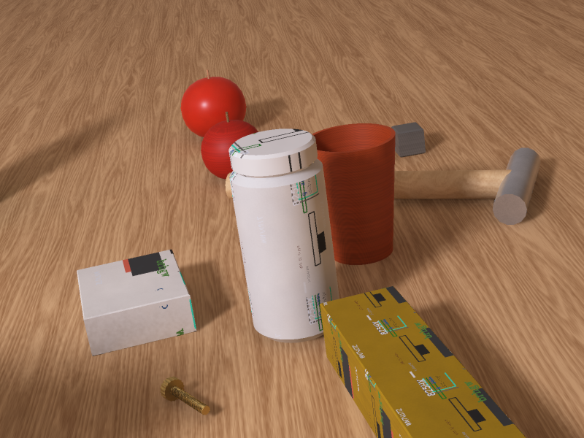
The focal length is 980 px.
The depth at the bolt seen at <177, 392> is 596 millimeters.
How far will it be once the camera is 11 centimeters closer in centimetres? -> It works out to 48.6 centimeters.
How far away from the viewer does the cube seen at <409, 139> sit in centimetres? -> It's 96.1 centimeters away.
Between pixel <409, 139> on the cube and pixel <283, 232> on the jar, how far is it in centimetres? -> I get 37.6 centimeters.
